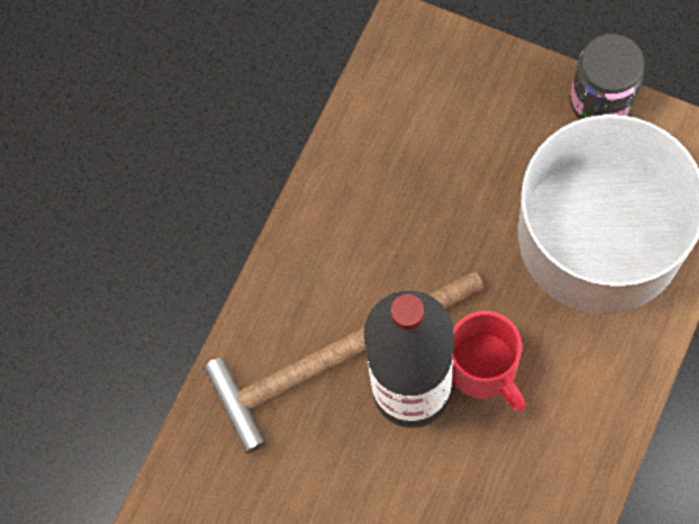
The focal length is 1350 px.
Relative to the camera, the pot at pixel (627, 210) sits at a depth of 5.2 ft.
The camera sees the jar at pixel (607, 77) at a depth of 5 ft.
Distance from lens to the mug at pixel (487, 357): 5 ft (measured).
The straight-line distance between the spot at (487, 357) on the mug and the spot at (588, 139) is 0.9 ft.
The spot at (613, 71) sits 5 ft from the camera.
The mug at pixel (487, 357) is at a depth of 5 ft.
